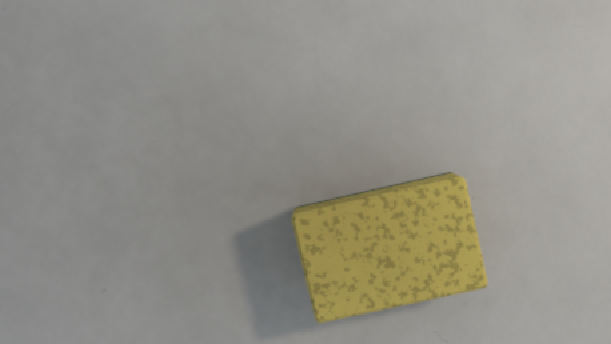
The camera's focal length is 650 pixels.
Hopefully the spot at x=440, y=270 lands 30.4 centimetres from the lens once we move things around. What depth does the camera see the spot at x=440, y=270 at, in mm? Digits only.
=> 396
